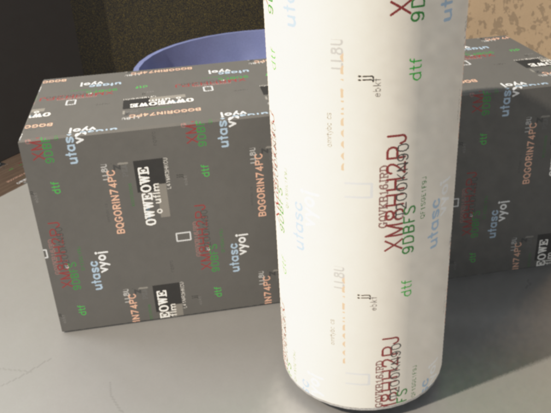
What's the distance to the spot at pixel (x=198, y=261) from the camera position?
265 millimetres

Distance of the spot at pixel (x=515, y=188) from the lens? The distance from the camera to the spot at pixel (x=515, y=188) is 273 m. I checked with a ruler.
About 273 millimetres, going by the photo. Is 273 m a typo?

